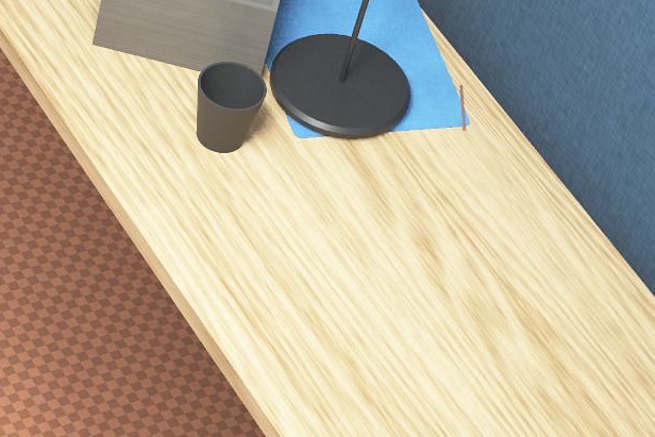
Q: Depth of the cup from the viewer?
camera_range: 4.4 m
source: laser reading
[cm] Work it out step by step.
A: Distance ≈ 440.0 cm (your figure)
No estimate is needed, so the answer is 440.0 cm.
